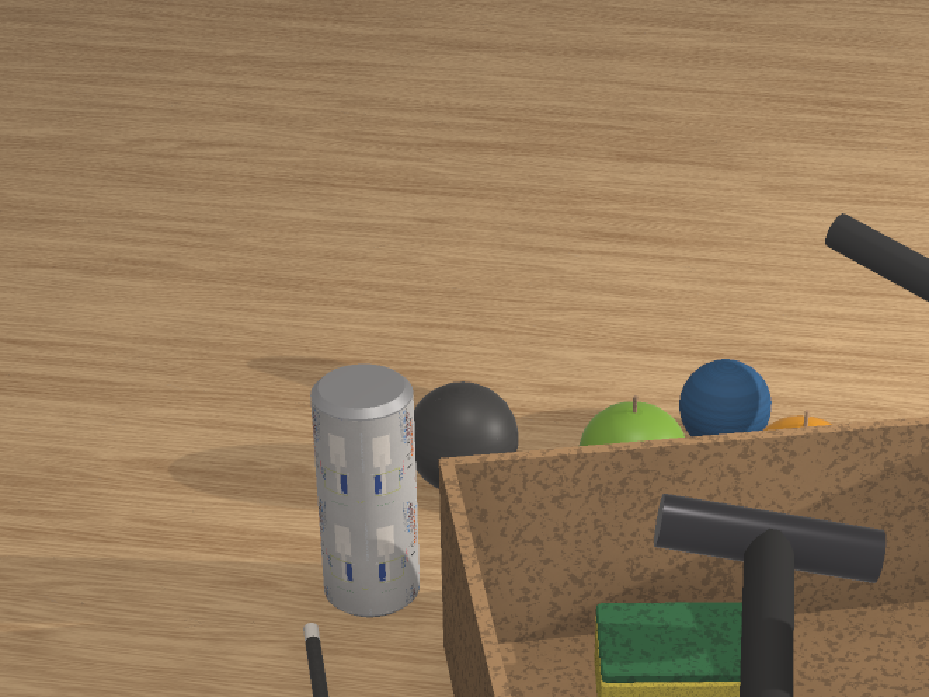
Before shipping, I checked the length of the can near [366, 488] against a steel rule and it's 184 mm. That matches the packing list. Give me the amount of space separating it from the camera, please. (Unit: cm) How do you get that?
Actual span ≈ 18.4 cm (as stated)
Edge pixels: (360, 364), (369, 615)
Span in the image = √((369 − 360)² + (615 − 364)²) = 251 px
Focal length ≈ 1910 px
Distance from the camera = focal length × actual span / span in the image = 1910 × 18.4 / 251 = 140.0 cm
